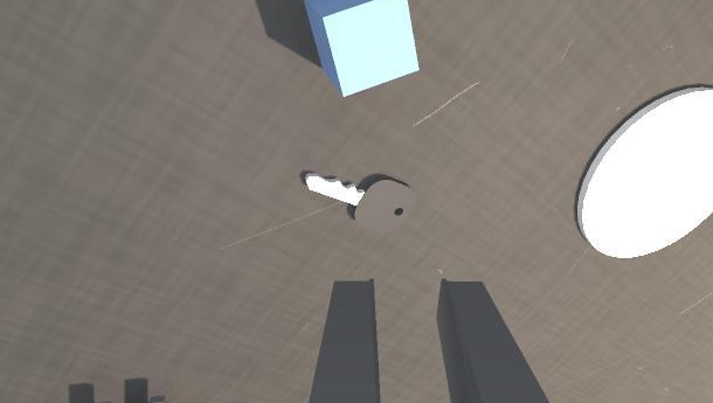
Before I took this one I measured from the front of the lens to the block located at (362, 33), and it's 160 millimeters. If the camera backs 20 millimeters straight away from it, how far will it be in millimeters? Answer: 180 millimeters
